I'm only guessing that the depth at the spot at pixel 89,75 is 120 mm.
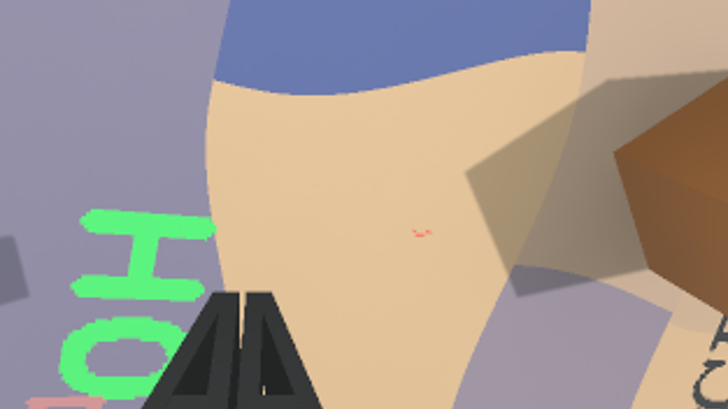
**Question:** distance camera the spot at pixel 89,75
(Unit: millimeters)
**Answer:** 96

